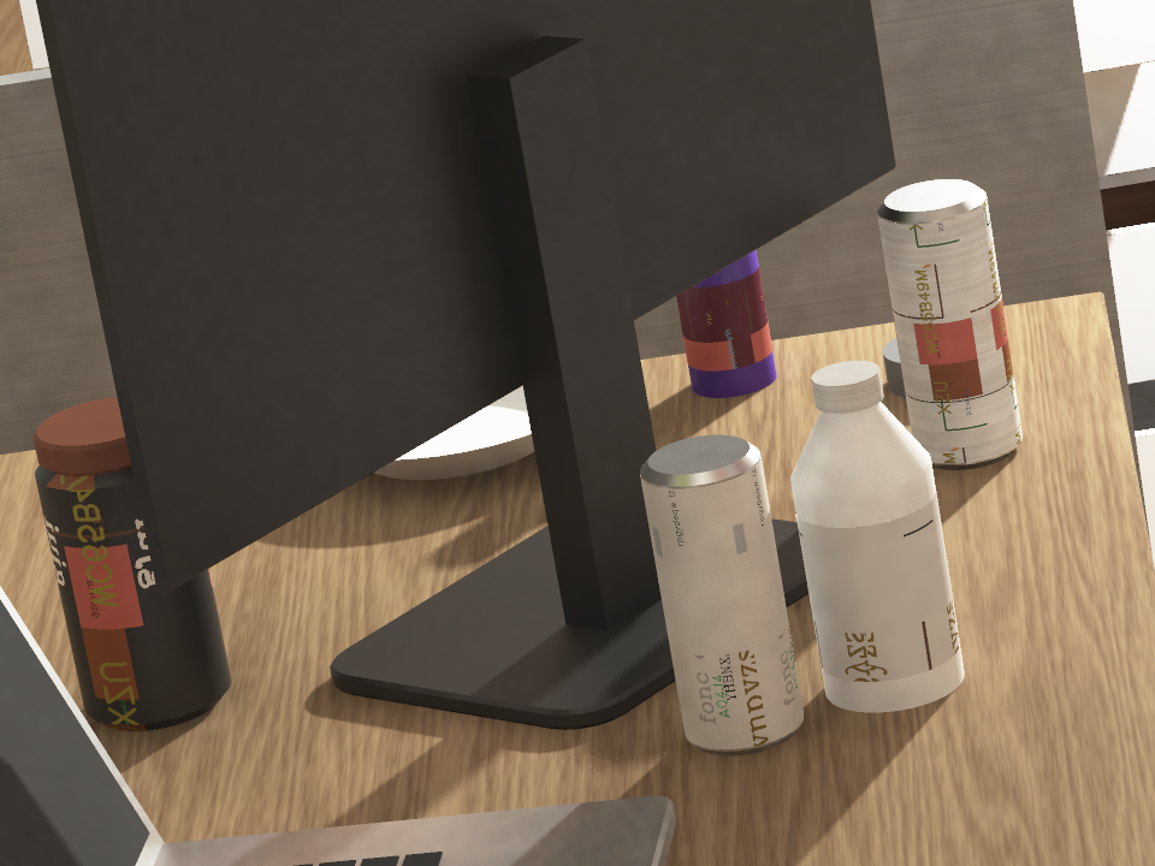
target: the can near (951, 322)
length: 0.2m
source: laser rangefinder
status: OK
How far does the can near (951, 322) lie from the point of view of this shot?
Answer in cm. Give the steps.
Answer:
True size ≈ 20.0 cm, as given
Edges: (928, 180), (971, 468)
Size in pixels = √((971 − 928)² + (468 − 180)²) = 291 px
Focal length ≈ 5860 px
Depth = focal length × true size / size in pixels = 5860 × 20.0 / 291 = 402.7 cm
